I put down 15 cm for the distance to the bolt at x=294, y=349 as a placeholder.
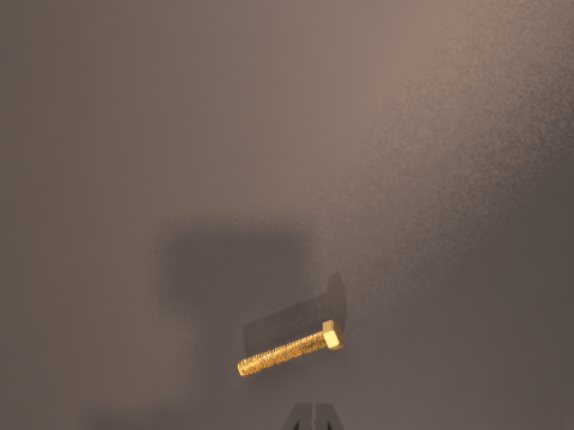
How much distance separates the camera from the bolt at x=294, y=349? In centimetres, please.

~16.9 cm

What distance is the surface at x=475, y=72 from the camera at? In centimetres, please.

~15 cm

